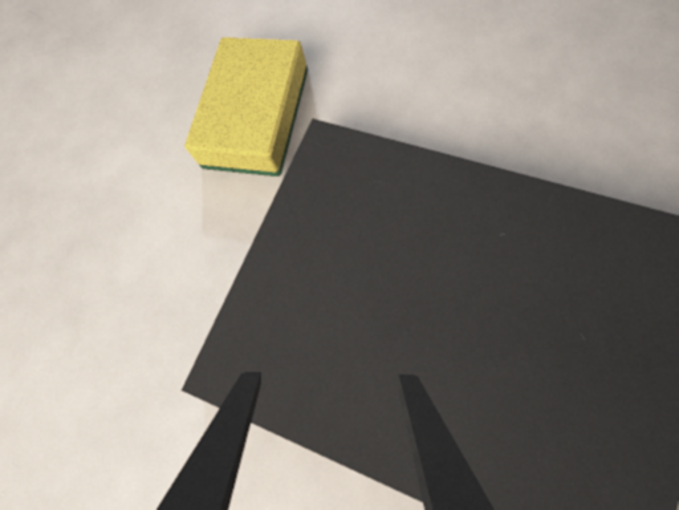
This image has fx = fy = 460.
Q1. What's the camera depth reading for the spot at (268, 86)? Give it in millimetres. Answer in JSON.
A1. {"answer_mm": 308}

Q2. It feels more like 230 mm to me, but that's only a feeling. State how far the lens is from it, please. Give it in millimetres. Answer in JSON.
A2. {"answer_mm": 308}

